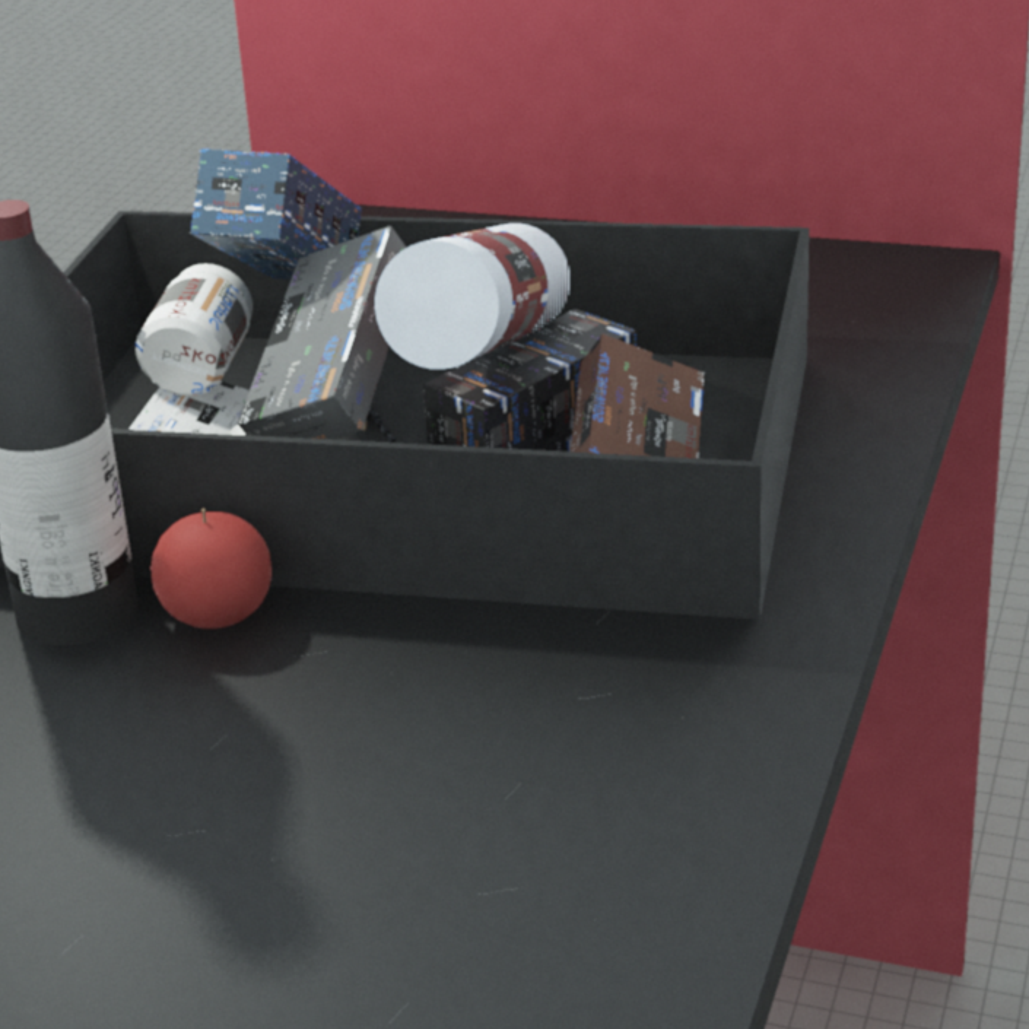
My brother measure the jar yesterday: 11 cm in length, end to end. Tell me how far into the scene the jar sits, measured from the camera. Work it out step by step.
Actual size: about 11.0 cm (as stated)
Edge pixels: (161, 387), (230, 272)
Apparent size = sqrt((230 - 161)^2 + (387 - 272)^2) = 134 px
Focal length: about 2140 px
Depth = focal length * actual size / apparent size = 2140 * 11.0 / 134 = 175.7 cm
